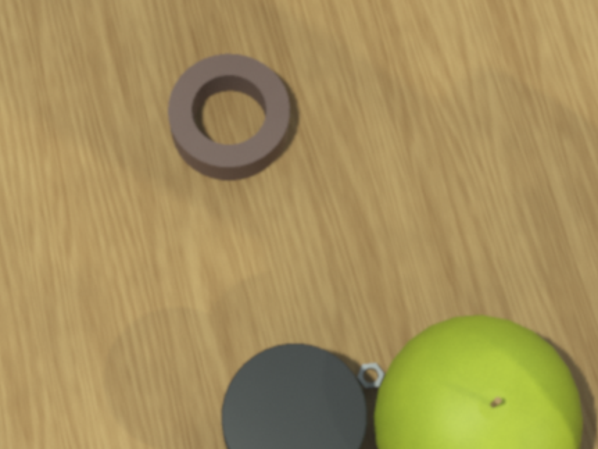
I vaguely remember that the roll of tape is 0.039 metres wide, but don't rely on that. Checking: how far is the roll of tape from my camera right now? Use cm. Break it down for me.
Real size ~ 5.1 cm
Endpoints: (168, 117), (289, 117)
Size in pixels = 289 - 168 = 121 px
Focal length ~ 1360 px
Distance = focal length * real size / size in pixels = 1360 * 5.1 / 121 = 57.3 cm
